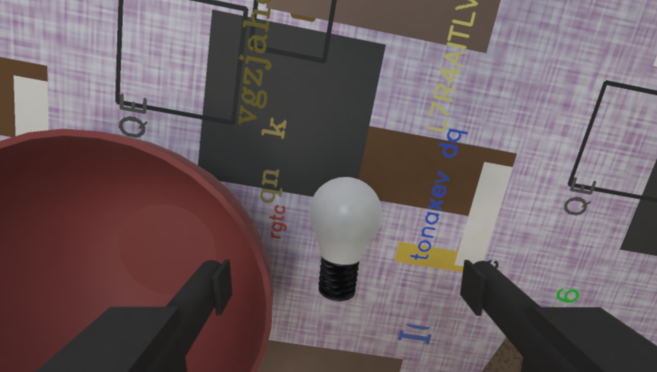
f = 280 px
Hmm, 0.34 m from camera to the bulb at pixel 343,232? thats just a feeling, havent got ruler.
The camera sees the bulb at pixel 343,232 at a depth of 0.16 m.
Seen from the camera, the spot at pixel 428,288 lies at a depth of 0.218 m.
